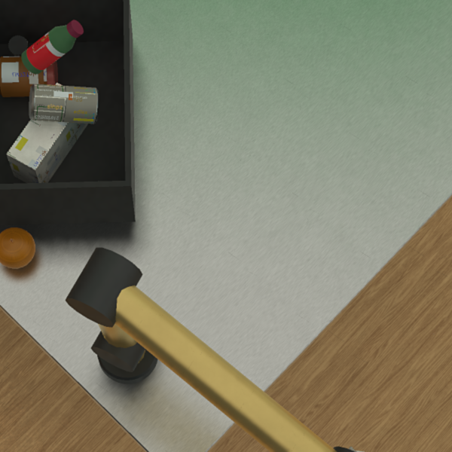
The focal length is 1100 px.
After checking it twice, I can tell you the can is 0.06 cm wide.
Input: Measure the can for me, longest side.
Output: Somewhere around 0.12 m.
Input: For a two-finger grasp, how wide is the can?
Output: It looks closer to 0.06 m, so I'd double-check that 0.06 cm.
